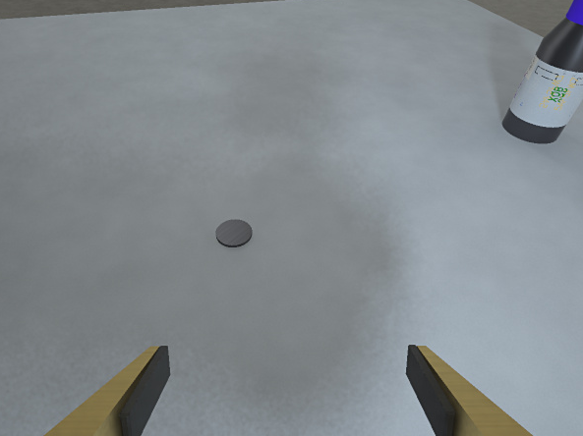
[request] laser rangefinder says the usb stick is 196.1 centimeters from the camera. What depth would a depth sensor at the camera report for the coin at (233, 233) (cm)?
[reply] 21.8 centimeters
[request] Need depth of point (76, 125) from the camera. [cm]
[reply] 29.6 centimeters
